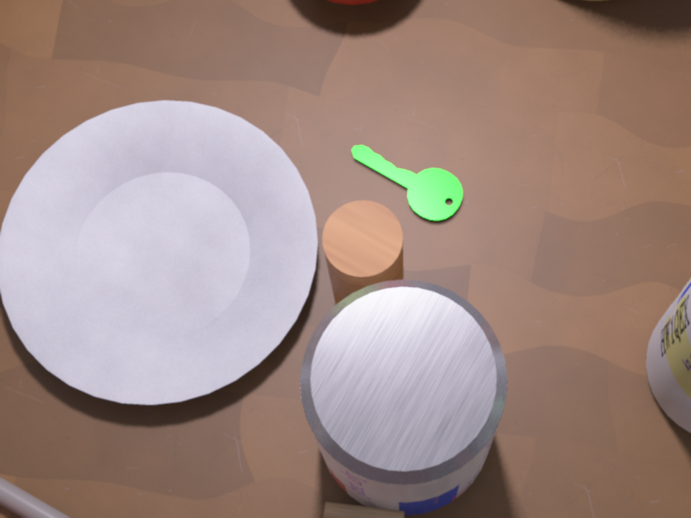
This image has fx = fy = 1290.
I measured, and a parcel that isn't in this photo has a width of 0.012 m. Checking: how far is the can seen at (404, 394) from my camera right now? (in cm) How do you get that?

Physical size: about 7.2 cm
Endpoints: (301, 372), (500, 418)
Size in pixels = sqrt((500 - 301)^2 + (418 - 372)^2) = 204 px
Depth = focal length * physical size / size in pixels = 1290 * 7.2 / 204 = 45.5 cm
